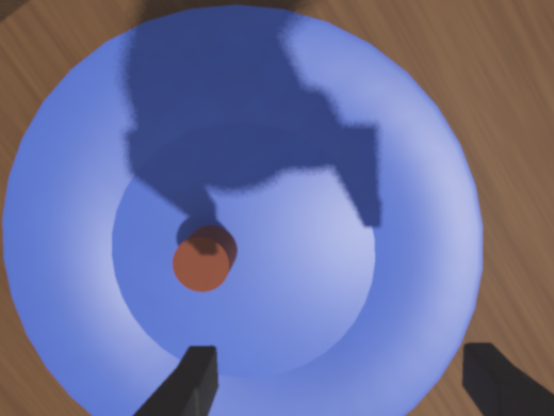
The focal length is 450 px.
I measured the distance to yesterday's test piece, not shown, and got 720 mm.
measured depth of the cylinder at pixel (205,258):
229 mm.
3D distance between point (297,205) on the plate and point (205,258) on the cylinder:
60 mm.
